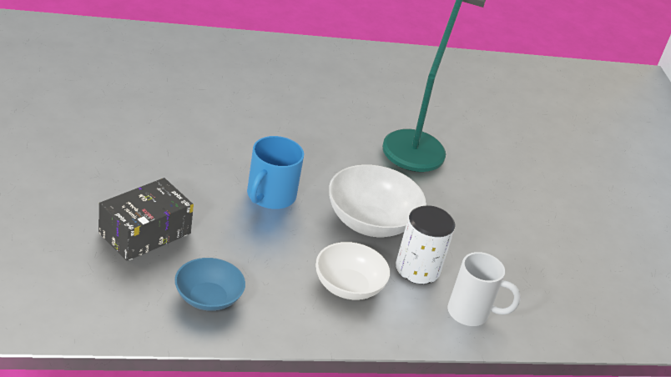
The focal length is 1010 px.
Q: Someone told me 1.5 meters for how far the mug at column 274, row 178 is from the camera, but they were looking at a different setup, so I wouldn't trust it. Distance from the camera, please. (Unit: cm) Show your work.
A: Physical span ≈ 12.1 cm
Edges: (270, 207), (280, 137)
Span in pixels = √((280 − 270)² + (207 − 137)²) = 71 px
Depth = focal length × physical span ÷ span in pixels = 1010 × 12.1 ÷ 71 = 172.1 cm
